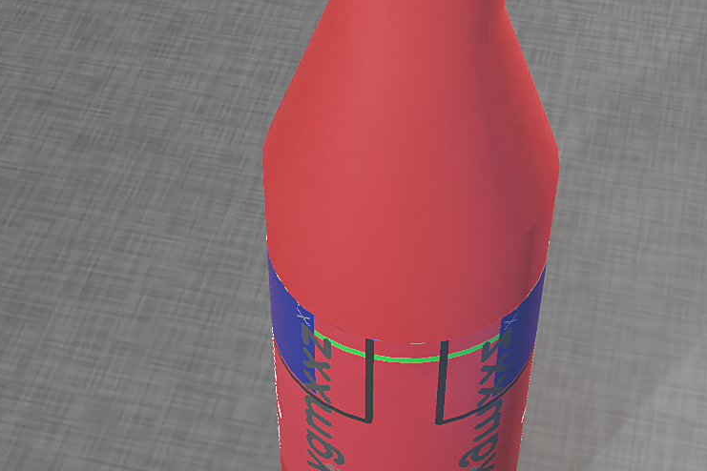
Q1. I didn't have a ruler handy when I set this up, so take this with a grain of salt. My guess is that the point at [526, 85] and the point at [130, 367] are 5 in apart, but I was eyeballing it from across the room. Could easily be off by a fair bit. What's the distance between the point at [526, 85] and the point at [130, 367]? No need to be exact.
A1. 8 in

